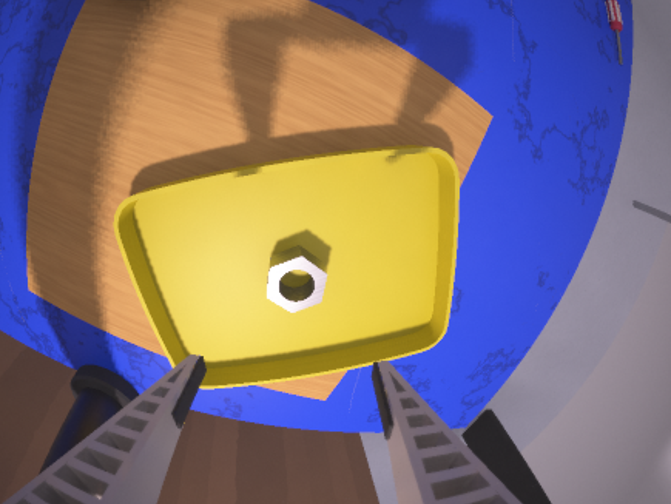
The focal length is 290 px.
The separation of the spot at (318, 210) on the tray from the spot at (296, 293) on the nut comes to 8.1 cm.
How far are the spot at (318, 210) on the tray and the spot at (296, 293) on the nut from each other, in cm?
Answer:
Straight line: 8.1 cm.
